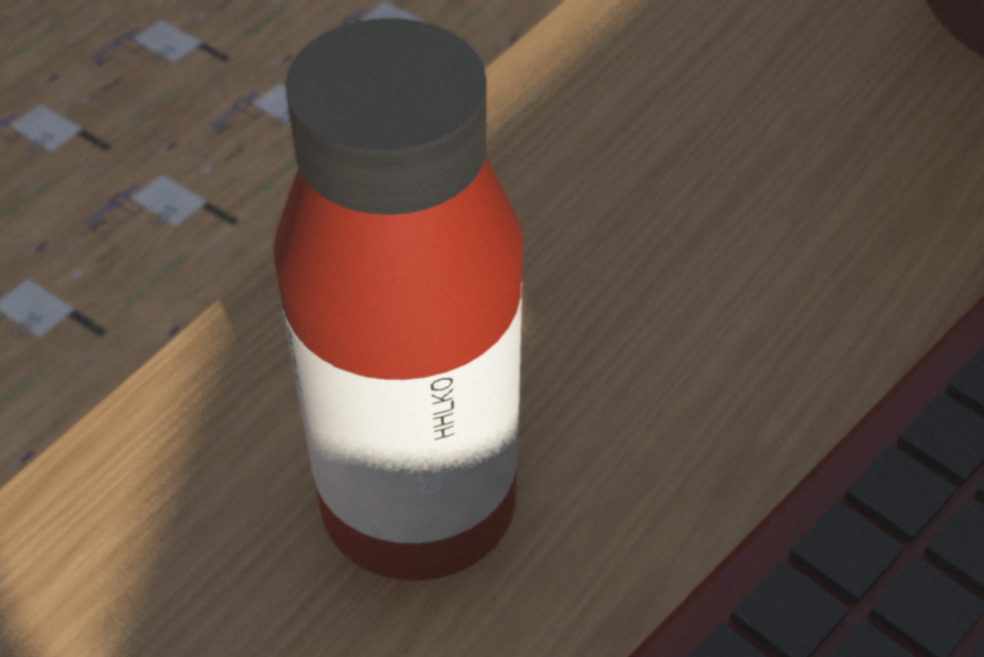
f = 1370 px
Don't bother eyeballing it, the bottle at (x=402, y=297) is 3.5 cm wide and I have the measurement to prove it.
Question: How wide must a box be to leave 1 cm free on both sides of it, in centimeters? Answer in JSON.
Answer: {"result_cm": 5.5}

